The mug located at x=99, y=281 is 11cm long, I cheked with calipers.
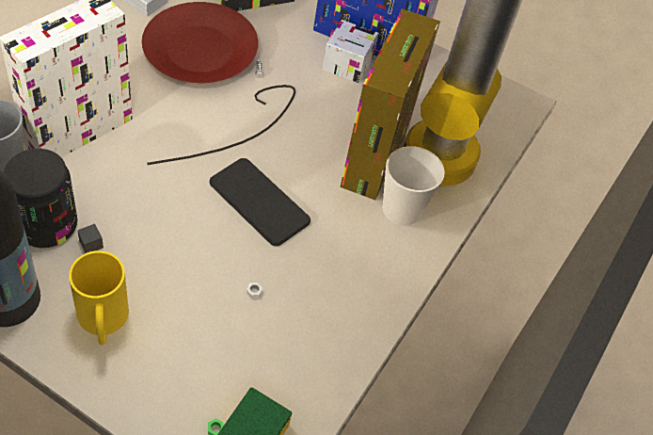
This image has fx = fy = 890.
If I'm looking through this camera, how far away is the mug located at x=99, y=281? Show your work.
Real span: about 11.0 cm (your figure)
Endpoints: (92, 251), (108, 333)
Span in the image = sqrt((108 - 92)^2 + (333 - 251)^2) = 84 px
Distance = focal length * real span / span in the image = 890 * 11.0 / 84 = 116.5 cm
